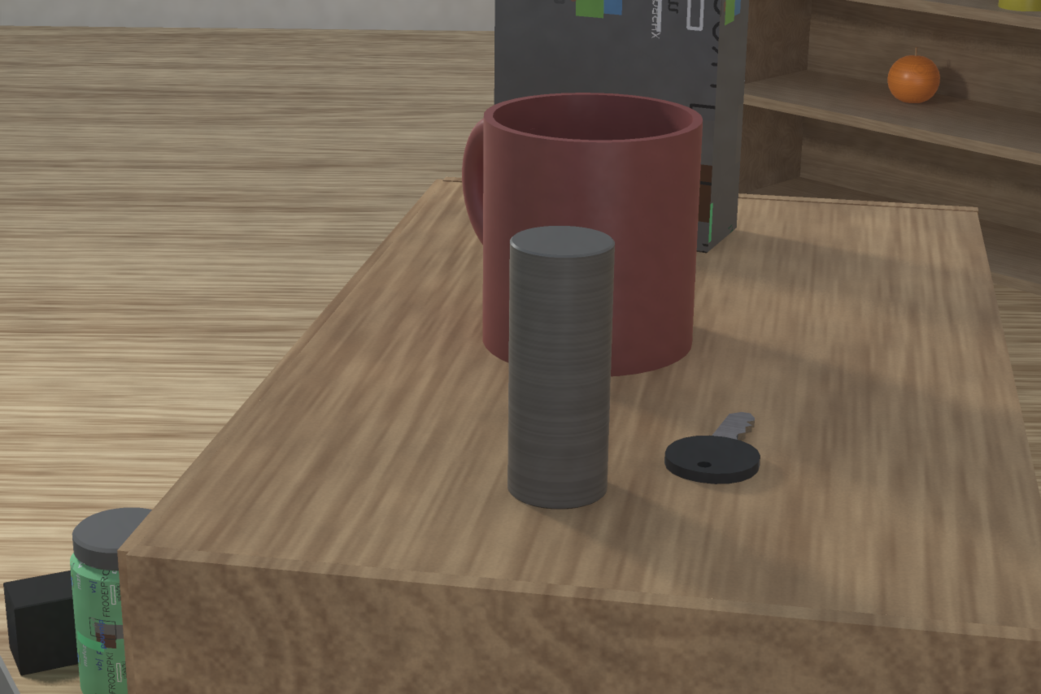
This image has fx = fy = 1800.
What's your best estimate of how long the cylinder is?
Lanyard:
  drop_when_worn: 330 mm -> About 75 mm.
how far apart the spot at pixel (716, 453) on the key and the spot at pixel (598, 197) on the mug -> About 93 mm.
